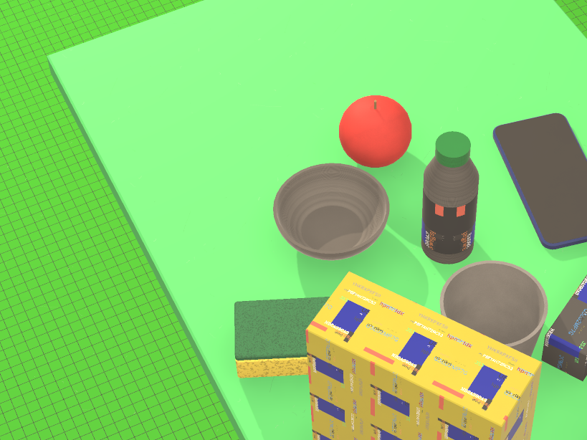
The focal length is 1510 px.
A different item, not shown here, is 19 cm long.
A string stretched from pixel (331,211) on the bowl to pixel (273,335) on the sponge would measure 17.2 cm.
